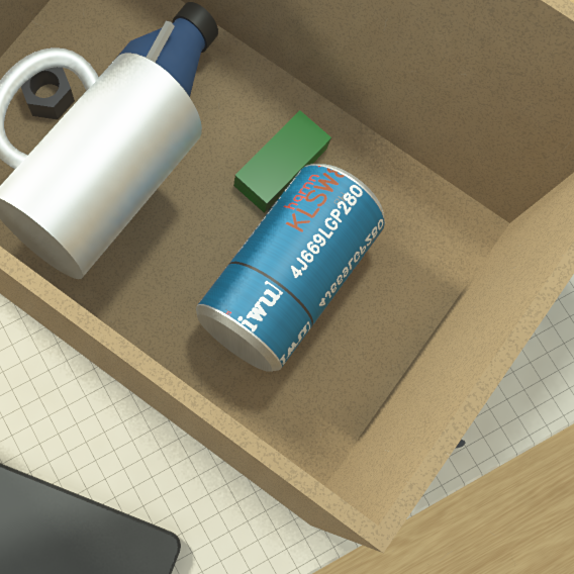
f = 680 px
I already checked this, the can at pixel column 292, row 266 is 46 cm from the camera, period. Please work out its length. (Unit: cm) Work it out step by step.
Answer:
Depth = 46.0 cm, as given
Opposite edges: (229, 349), (357, 179)
Size in pixels = √((357 - 229)² + (349 - 179)²) = 213 px
Actual size = depth × size in pixels / focal length = 46.0 × 213 / 680 = 14.4 cm
